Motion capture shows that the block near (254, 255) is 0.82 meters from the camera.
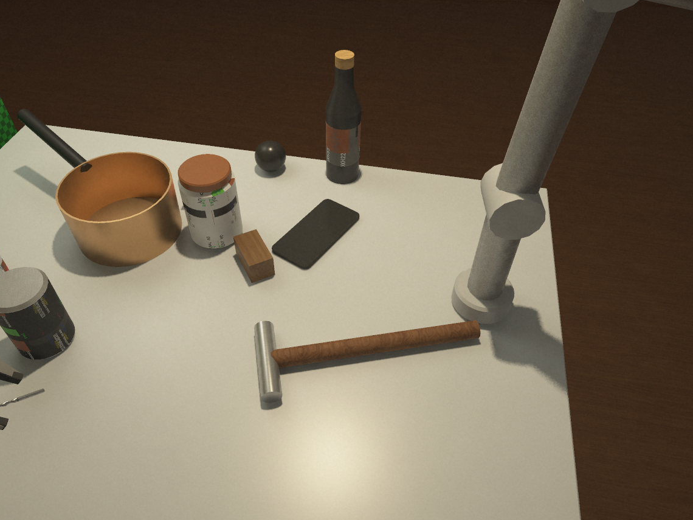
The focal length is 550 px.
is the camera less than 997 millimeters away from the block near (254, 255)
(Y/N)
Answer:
Y.
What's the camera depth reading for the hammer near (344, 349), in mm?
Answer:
727 millimeters.
